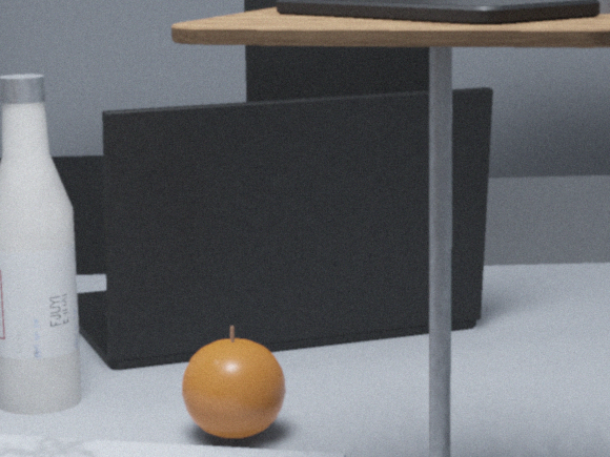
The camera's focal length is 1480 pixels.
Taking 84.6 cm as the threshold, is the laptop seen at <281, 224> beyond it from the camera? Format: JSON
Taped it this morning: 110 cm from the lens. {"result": true}
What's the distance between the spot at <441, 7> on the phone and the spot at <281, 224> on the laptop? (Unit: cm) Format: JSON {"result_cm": 48.2}
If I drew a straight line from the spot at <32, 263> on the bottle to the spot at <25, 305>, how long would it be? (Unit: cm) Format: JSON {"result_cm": 2.9}
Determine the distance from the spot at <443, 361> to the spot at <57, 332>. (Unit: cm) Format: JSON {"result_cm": 34.9}
